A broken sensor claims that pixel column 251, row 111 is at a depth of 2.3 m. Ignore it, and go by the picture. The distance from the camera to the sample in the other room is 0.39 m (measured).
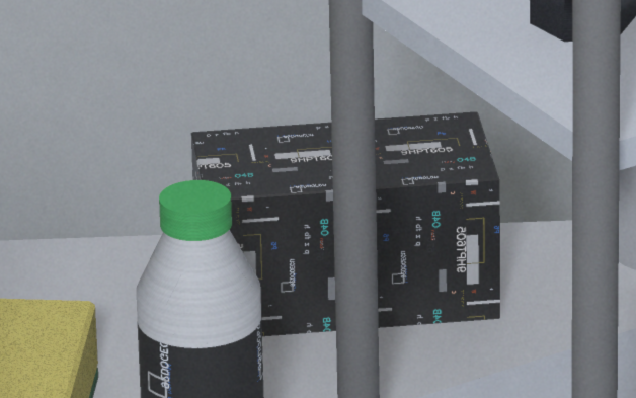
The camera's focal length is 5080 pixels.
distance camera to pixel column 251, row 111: 2.6 m
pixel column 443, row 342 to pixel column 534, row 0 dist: 0.3 m
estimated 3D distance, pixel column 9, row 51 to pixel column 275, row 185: 0.4 m
